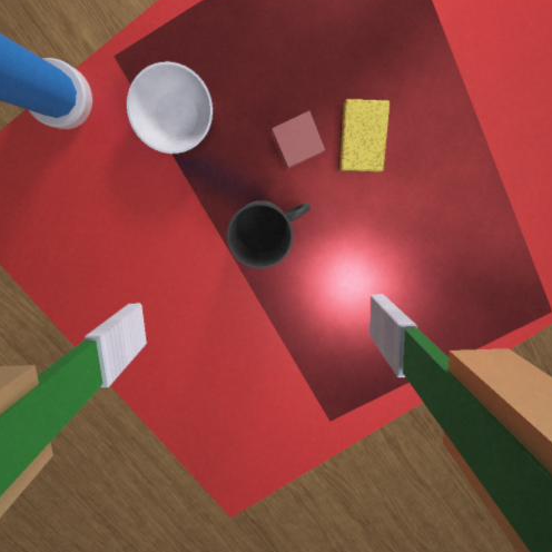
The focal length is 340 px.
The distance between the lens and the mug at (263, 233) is 53.6 centimetres.
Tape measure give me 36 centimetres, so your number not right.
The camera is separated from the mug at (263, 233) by 36 centimetres.
